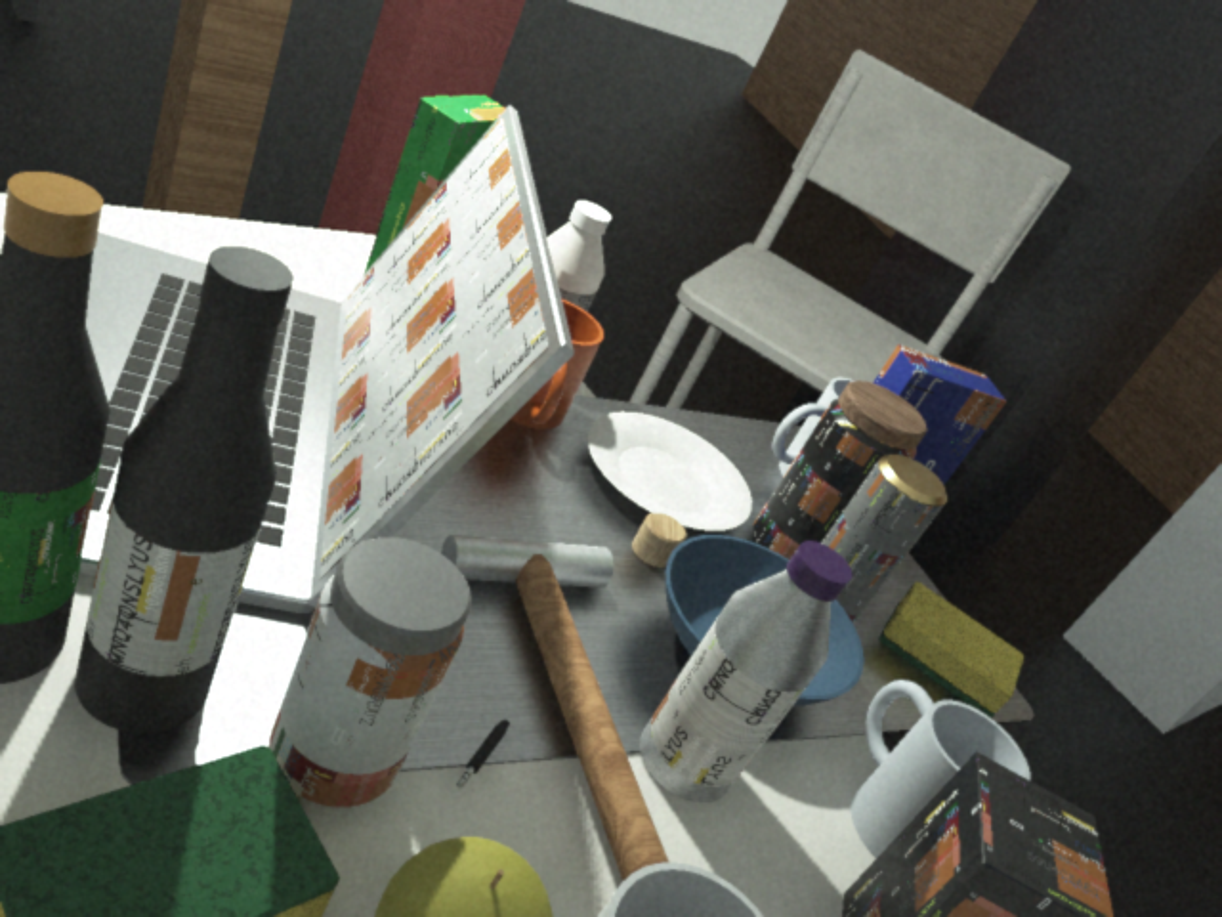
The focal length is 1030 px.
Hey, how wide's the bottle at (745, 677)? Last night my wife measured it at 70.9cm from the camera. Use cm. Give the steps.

Depth ~ 70.9 cm, as given
Endpoints: (706, 636), (793, 702)
Span in pixels = sqrt((793 - 706)**2 + (702 - 636)**2) = 109 px
Real span = depth * span in pixels / focal length = 70.9 * 109 / 1030 = 7.5 cm
